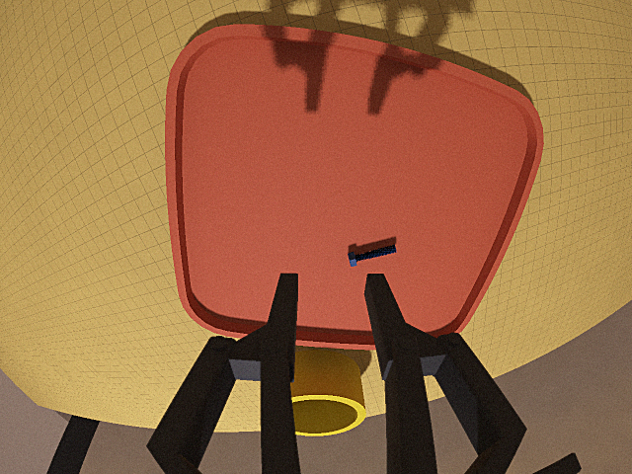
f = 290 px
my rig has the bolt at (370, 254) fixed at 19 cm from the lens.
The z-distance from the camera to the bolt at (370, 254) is 19 cm.
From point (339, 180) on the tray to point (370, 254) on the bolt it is 5.4 cm.
